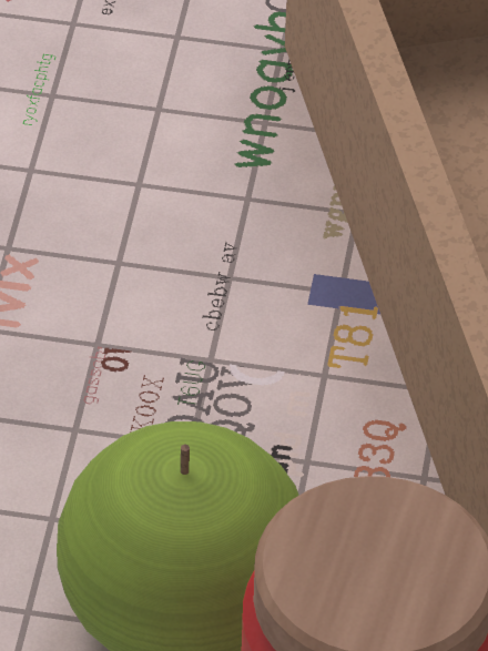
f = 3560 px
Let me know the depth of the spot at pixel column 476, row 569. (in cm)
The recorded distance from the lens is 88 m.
It looks closer to 87.5 cm, so I'd double-check that 88 m.
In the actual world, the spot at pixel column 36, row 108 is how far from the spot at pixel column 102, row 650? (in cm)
22.9 cm.
